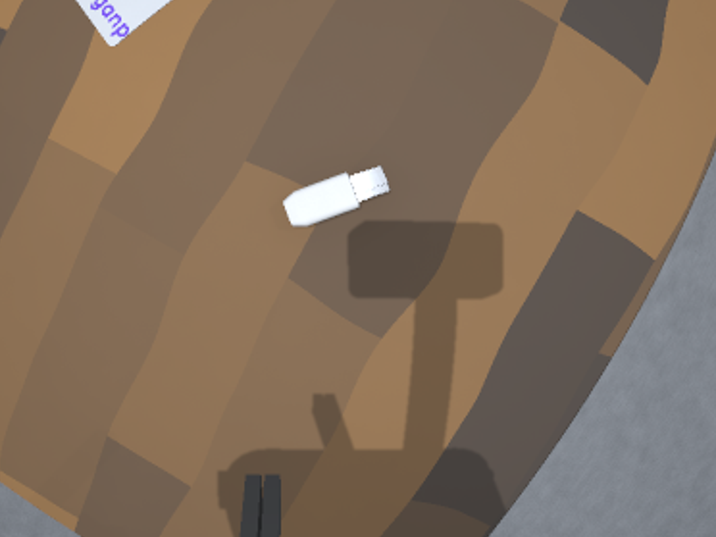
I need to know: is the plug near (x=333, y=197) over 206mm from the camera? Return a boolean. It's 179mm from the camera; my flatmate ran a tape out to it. false
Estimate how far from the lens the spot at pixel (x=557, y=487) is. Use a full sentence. The spot at pixel (x=557, y=487) is at a depth of 929mm.
